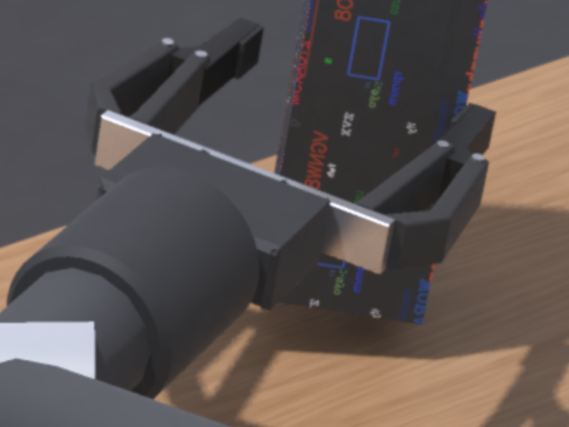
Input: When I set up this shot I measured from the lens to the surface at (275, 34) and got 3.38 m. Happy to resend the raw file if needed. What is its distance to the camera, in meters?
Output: 3.38 m
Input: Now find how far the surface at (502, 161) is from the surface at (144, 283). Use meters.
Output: 0.39 m
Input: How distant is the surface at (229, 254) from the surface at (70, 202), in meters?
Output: 1.8 m
